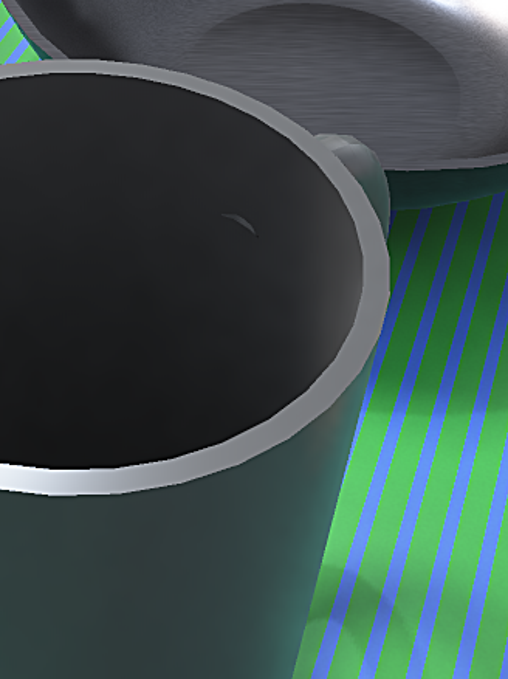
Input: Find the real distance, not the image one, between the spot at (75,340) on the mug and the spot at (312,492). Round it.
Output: 7 centimeters
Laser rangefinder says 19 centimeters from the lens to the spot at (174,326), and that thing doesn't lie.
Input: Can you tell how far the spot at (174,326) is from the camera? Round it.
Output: 19 centimeters
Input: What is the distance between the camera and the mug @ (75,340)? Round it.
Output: 20 centimeters
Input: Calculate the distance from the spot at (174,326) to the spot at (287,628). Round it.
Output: 5 centimeters
